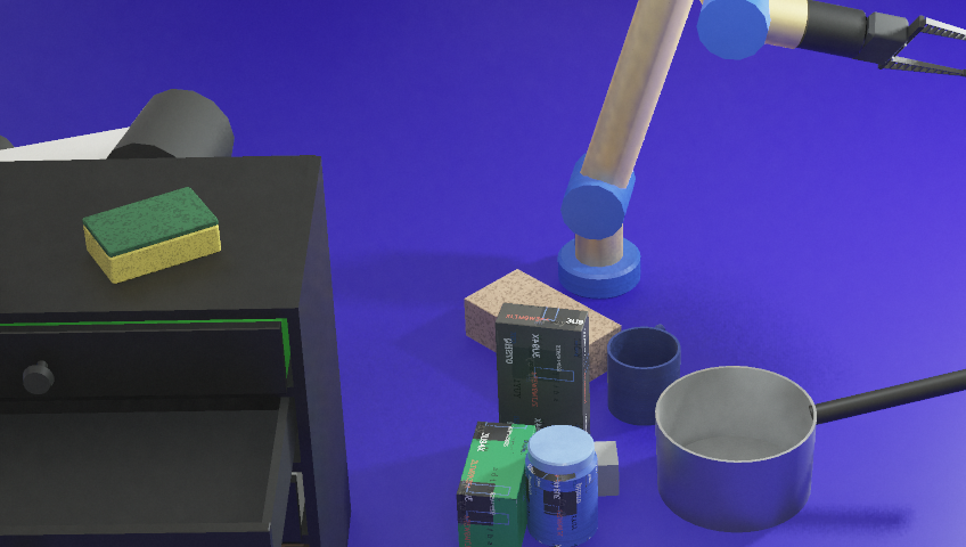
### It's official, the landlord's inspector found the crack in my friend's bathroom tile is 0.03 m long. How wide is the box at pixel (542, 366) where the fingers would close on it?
around 0.1 m

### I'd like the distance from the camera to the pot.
around 2.69 m

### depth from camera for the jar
around 2.5 m

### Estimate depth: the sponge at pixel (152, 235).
around 2.2 m

